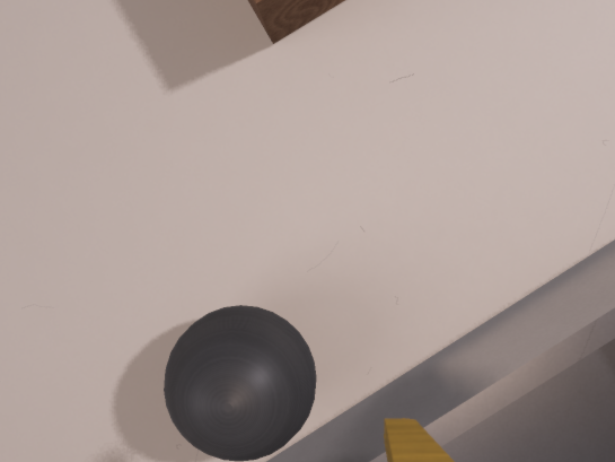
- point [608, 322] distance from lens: 135 mm
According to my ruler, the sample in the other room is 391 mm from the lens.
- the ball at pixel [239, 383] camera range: 141 mm
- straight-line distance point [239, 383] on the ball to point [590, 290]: 89 mm
